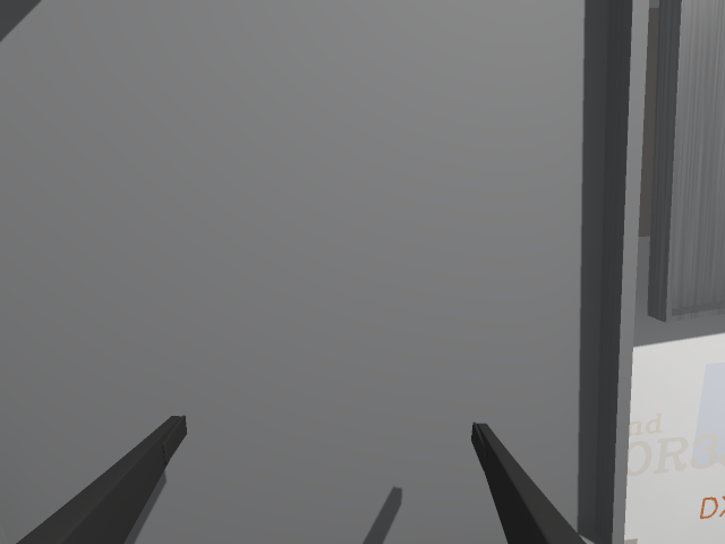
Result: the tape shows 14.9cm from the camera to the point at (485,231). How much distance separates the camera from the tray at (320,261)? The depth of the tray at (320,261) is 14.6cm.
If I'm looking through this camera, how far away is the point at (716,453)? Along the camera's viewing axis, the point at (716,453) is 18.3cm out.
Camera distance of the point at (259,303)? The point at (259,303) sits 14.8cm from the camera.
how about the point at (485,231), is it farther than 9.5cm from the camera Yes
